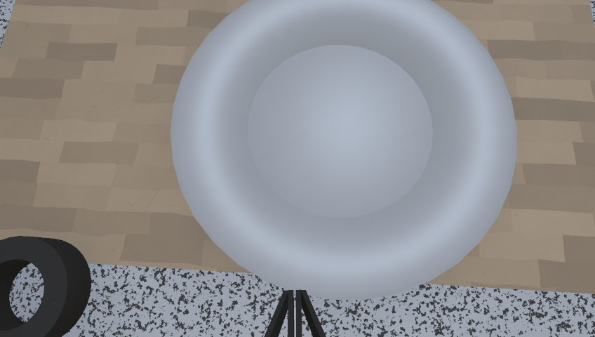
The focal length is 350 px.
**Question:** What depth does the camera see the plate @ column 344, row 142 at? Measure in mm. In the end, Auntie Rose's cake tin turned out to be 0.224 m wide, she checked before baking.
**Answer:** 196mm

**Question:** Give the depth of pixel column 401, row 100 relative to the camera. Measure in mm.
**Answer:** 202mm

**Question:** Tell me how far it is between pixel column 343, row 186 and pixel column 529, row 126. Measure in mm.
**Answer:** 114mm

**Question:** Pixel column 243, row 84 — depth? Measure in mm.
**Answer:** 203mm

